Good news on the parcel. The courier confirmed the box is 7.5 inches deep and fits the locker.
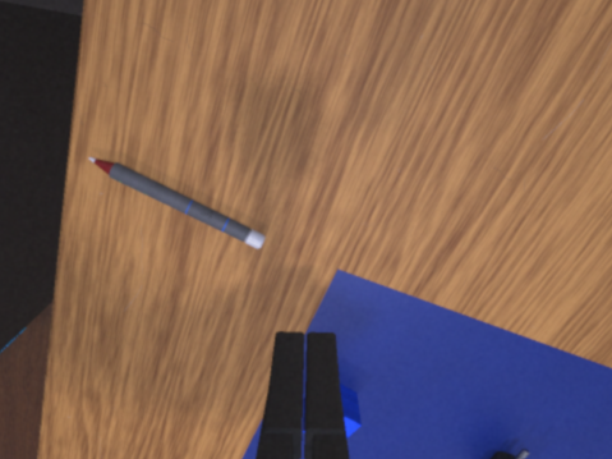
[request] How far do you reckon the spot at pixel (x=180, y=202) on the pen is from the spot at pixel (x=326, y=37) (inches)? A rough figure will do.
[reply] 4
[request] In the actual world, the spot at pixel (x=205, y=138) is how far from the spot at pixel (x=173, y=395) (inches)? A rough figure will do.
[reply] 7
